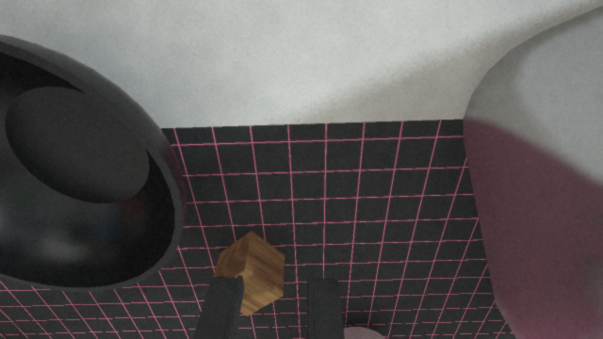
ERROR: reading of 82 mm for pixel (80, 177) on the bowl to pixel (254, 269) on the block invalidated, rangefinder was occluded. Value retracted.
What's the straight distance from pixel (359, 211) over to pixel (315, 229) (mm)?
26 mm
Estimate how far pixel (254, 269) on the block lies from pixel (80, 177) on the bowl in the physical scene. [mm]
93 mm
